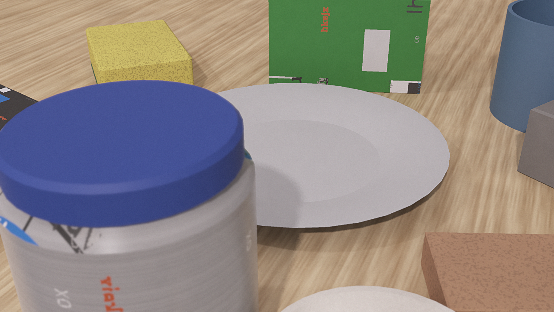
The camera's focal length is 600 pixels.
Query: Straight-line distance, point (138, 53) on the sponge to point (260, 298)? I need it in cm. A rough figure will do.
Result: 26
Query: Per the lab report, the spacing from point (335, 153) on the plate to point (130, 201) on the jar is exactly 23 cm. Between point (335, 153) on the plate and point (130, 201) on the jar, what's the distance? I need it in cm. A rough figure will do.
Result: 23
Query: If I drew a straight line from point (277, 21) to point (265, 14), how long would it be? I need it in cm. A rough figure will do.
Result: 22
